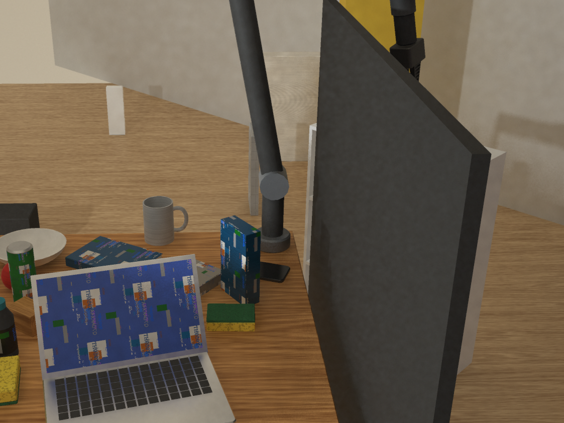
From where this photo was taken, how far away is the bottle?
around 1.36 meters

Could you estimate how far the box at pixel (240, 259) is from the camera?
around 1.54 meters

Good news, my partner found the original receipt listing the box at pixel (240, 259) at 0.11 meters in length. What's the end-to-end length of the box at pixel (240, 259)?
0.11 meters

